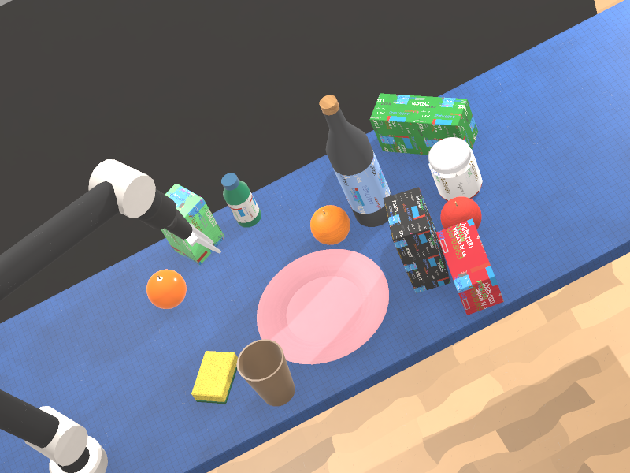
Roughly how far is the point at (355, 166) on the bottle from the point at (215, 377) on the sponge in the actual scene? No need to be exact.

0.4 metres

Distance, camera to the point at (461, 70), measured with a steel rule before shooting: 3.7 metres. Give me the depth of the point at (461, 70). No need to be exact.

3.7 metres

